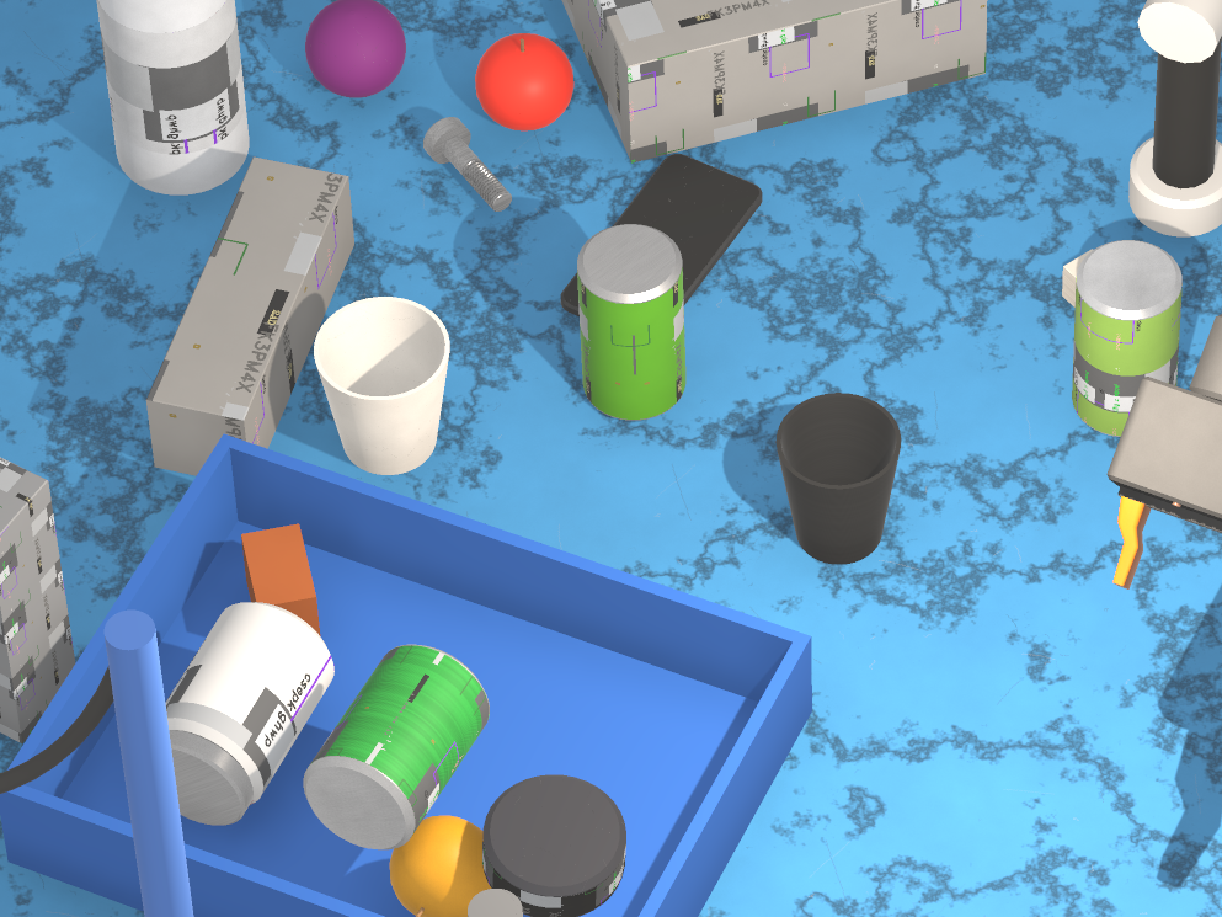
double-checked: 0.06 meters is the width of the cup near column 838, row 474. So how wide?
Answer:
0.06 meters.
